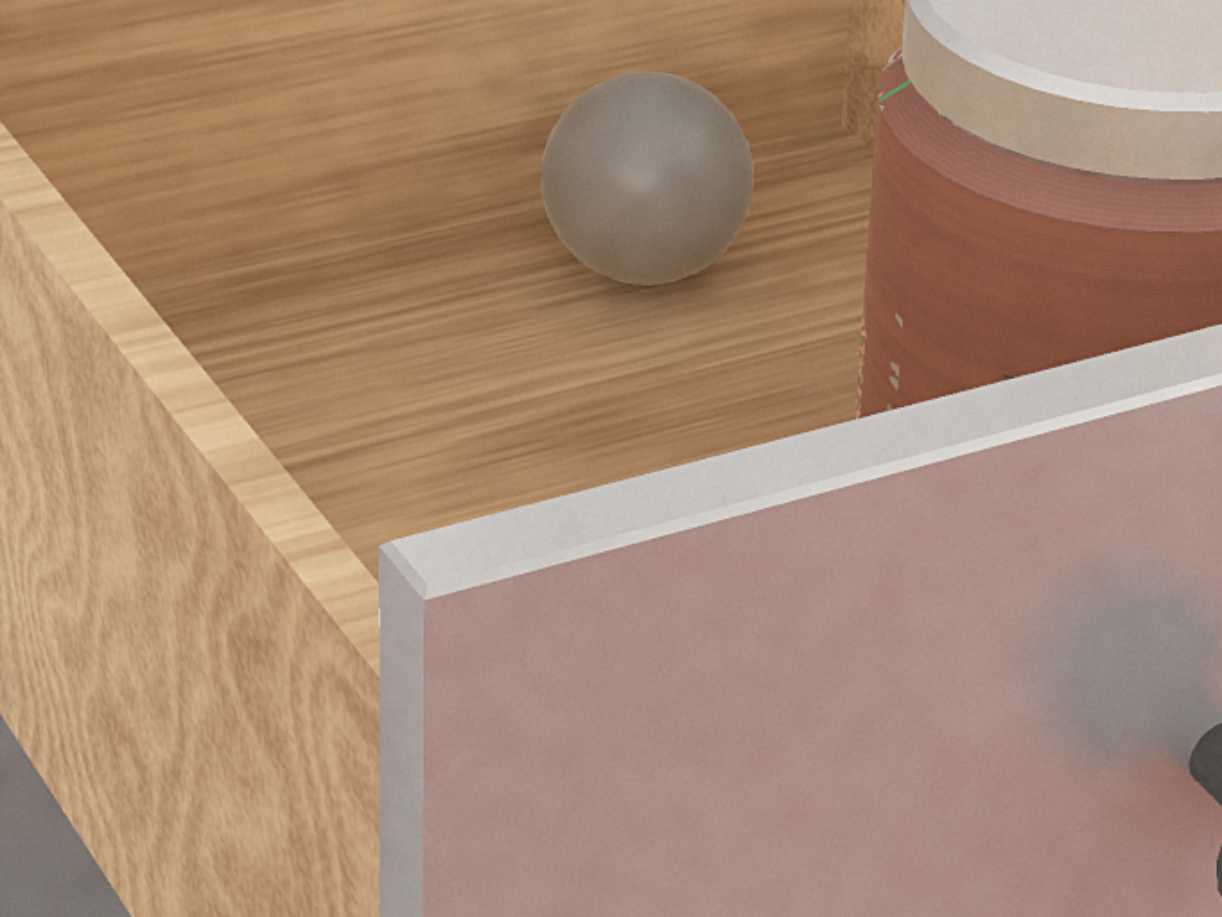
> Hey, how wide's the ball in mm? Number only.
39
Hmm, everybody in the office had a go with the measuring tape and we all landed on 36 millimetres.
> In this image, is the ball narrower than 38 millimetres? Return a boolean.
true
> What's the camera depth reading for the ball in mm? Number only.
655
